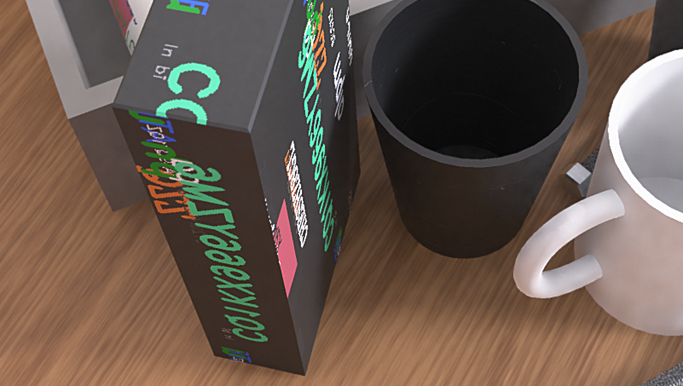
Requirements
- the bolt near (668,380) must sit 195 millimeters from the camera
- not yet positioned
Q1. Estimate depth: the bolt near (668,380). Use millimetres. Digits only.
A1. 440

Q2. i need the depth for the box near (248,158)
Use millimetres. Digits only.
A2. 310

